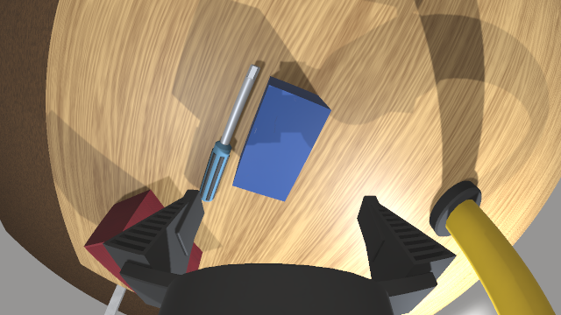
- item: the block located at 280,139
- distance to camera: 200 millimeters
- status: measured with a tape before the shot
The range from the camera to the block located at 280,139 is 200 millimeters.
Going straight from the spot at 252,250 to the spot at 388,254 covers 310 millimeters.
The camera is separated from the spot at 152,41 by 203 millimeters.
